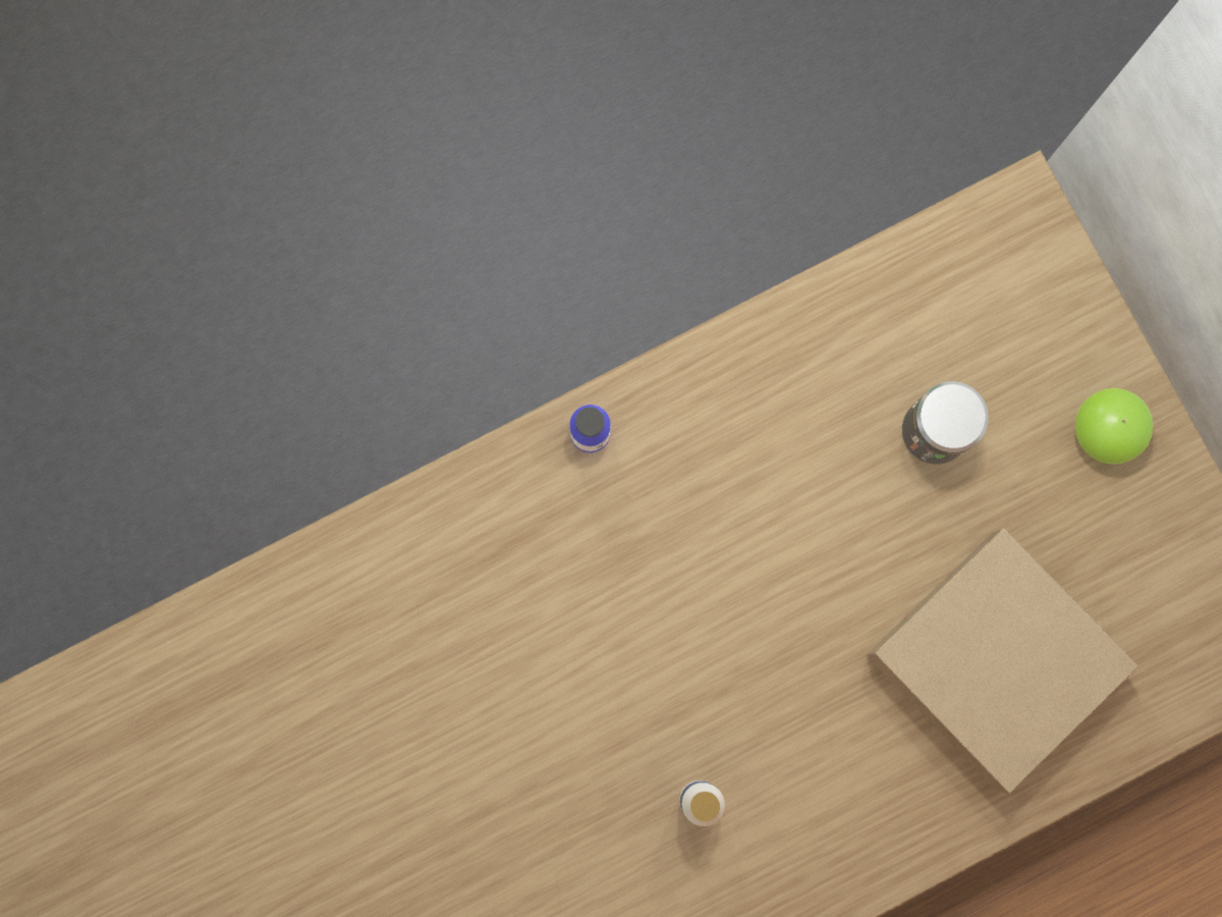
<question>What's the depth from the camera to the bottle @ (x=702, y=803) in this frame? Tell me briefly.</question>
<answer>The camera depth at the bottle @ (x=702, y=803) is 1.98 metres.</answer>
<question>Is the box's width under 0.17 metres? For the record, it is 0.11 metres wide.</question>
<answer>yes</answer>
